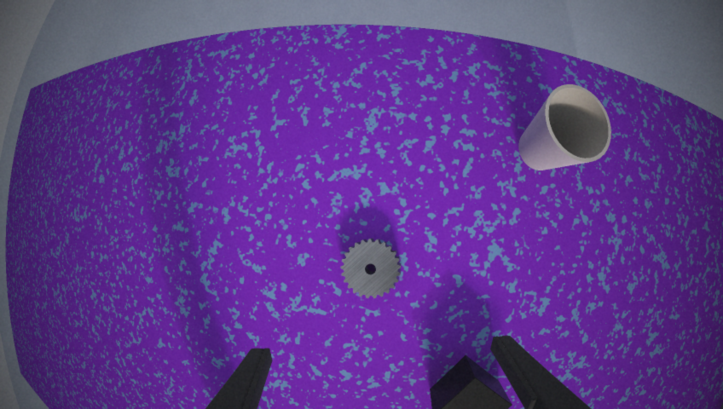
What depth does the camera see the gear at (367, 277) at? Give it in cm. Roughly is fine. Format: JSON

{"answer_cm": 28}

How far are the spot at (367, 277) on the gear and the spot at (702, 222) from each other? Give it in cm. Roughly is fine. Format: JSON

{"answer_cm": 47}

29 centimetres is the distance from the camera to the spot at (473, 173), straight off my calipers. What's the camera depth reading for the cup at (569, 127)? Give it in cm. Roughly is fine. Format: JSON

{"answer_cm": 24}

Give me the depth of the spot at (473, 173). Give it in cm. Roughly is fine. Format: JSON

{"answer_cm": 29}

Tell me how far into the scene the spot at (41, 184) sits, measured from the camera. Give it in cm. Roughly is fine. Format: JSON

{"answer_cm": 41}

